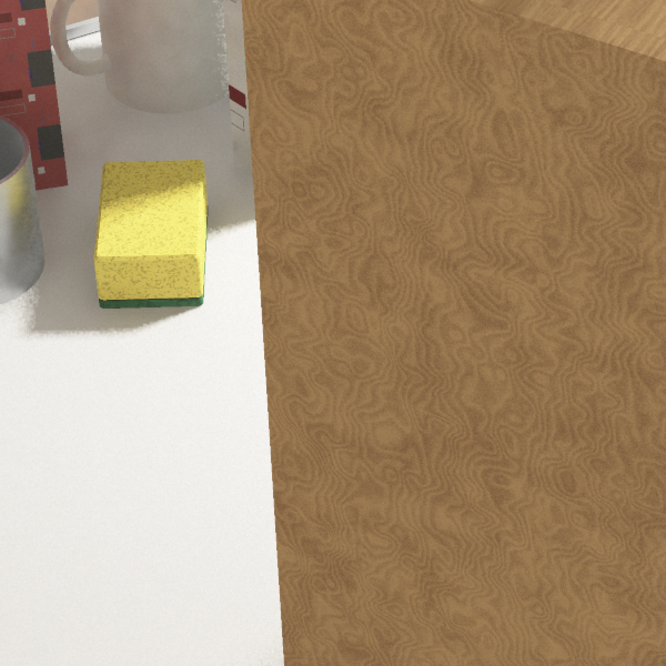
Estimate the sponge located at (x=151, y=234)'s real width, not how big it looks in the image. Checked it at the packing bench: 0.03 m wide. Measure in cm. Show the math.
Physical size = 3.0 cm (as stated)
No estimate is needed, so the answer is 3.0 cm.
